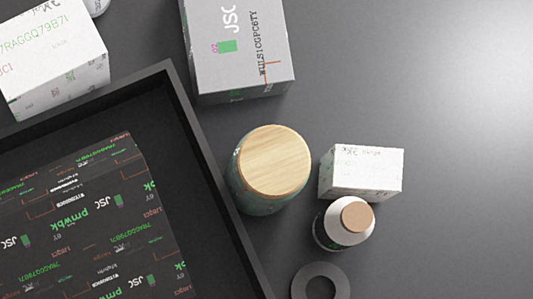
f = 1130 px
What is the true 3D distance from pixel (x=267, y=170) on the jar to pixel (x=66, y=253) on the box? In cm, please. 20.4 centimeters.
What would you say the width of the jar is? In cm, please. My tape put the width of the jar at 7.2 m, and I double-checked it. That 7.2 m doesn't fit this picture. I'd estimate 7.2 centimeters.
